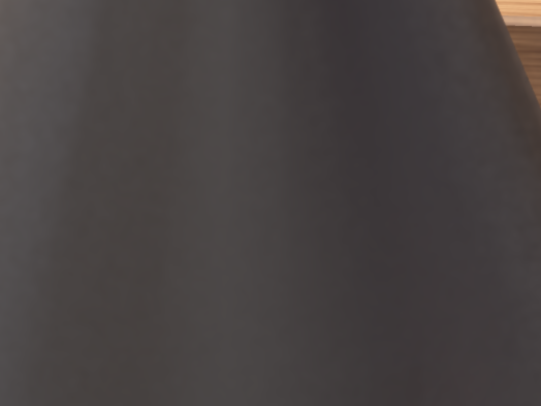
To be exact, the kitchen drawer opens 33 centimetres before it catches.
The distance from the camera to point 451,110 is 23 centimetres.
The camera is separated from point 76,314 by 22 centimetres.
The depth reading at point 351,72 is 22 centimetres.
